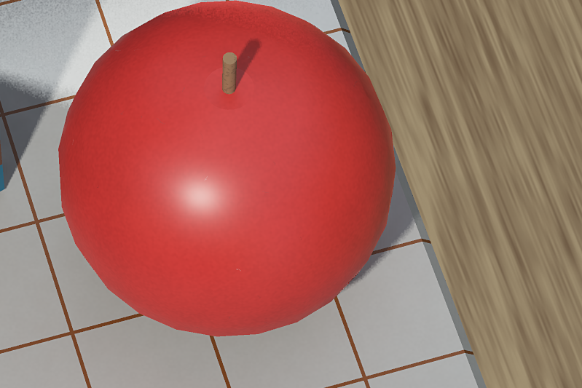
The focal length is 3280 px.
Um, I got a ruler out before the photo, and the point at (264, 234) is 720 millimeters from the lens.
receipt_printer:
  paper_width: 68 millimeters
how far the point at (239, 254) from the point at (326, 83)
44 millimeters

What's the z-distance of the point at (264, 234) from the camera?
720 millimeters

